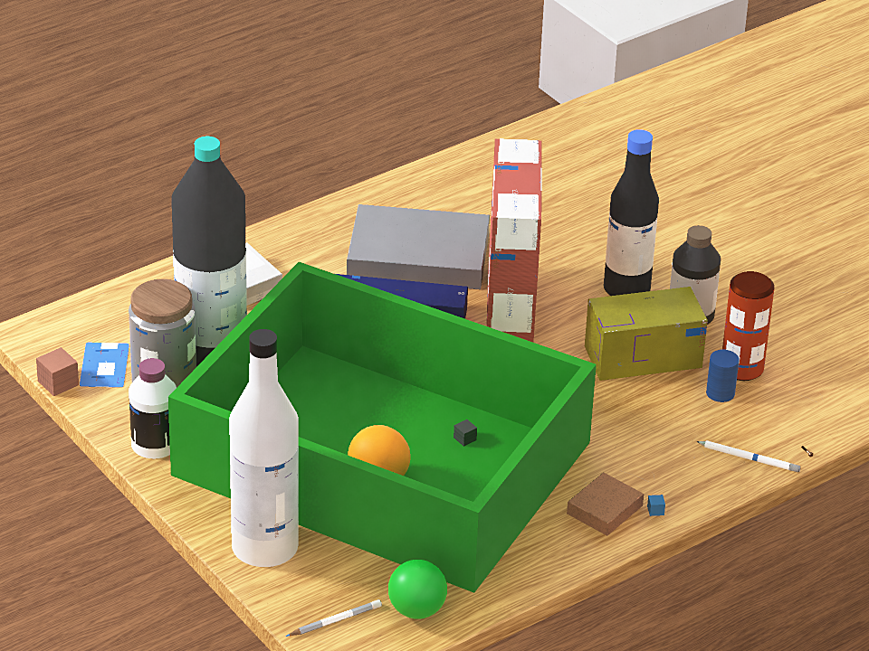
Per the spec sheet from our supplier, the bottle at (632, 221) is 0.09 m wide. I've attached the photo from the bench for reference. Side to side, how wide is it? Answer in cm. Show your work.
True size ~ 9.0 cm (your figure)
There's nothing to calculate: the width is 9.0 cm.
